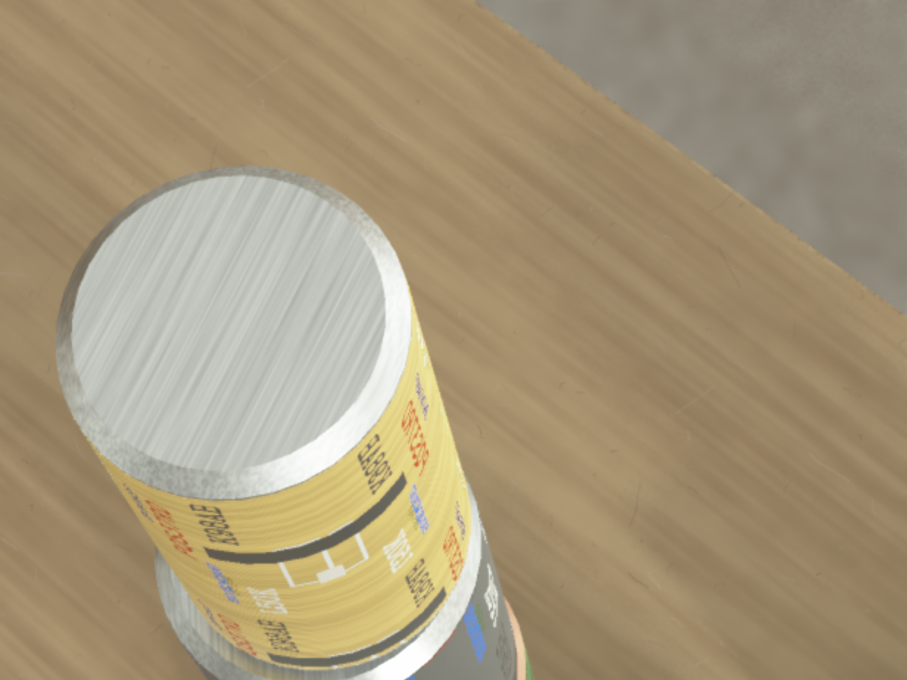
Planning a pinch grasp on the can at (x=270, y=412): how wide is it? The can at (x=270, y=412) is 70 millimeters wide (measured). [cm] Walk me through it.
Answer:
Physical size = 7.0 cm (from the question)
There's nothing to calculate: the width is 7.0 cm.
